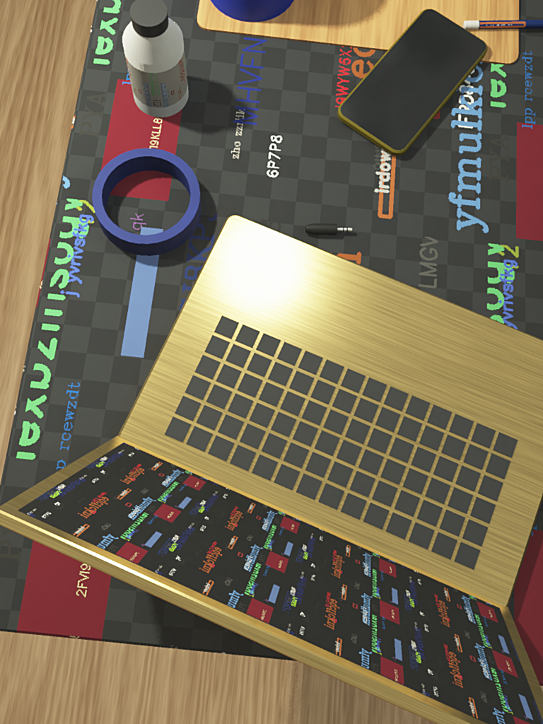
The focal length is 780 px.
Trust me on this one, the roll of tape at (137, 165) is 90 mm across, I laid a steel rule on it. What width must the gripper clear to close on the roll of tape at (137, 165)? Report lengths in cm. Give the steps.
Actual span ≈ 9.0 cm (your figure)
So the width is 9.0 cm.
